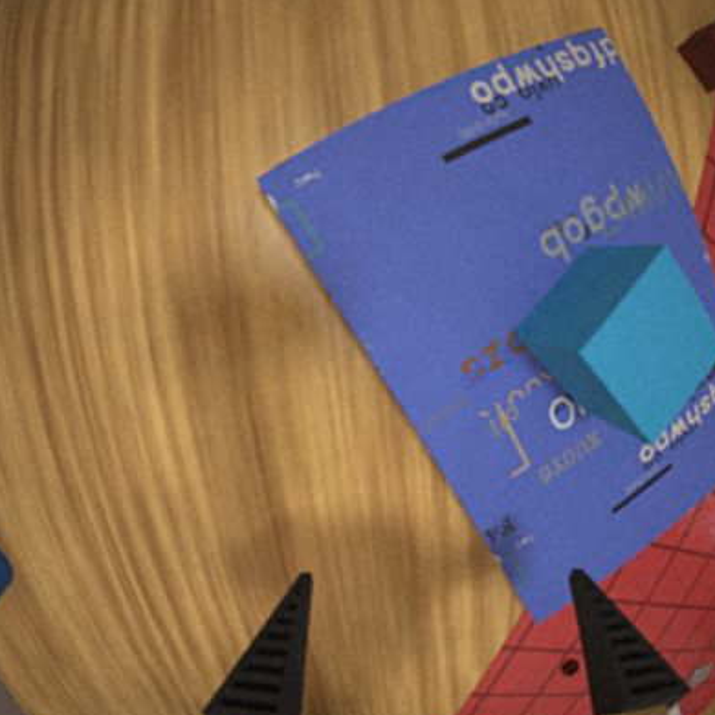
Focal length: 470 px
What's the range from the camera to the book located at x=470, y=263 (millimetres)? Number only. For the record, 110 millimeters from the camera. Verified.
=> 110
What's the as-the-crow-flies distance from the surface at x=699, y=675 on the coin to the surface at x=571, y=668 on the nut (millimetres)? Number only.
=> 115
